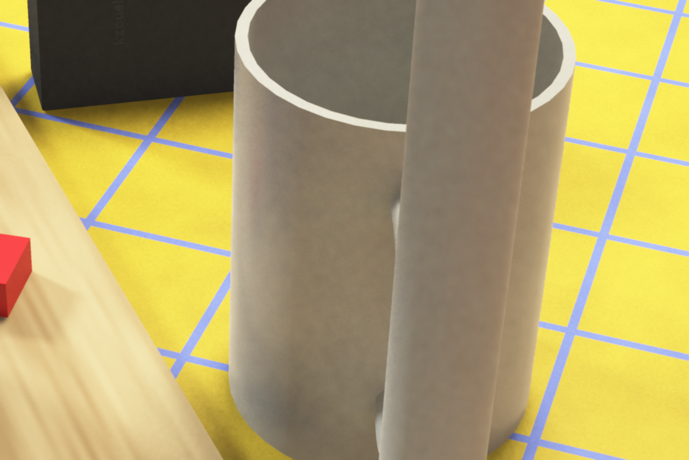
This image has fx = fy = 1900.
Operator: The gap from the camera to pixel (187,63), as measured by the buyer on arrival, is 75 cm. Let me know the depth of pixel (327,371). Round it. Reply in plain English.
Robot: 56 cm.
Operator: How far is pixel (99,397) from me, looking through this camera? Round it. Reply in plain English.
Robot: 58 cm from the camera.
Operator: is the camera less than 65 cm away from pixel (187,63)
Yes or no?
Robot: no
